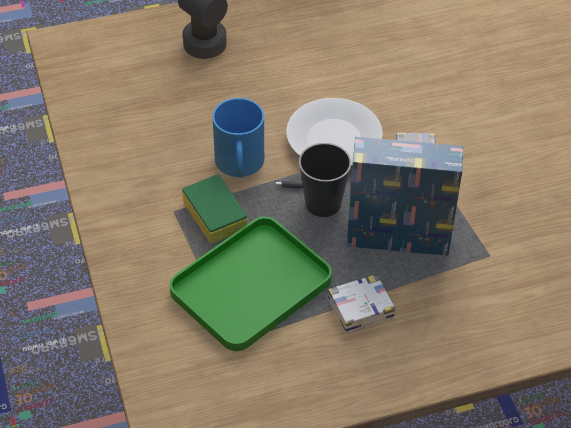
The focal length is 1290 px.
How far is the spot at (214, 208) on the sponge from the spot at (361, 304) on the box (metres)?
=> 0.3
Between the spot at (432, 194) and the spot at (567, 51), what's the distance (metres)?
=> 0.6
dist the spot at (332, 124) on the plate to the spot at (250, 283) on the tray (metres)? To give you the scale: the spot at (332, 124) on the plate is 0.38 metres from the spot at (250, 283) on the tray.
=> 0.38
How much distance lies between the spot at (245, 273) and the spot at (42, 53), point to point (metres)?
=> 0.65
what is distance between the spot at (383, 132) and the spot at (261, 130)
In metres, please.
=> 0.25
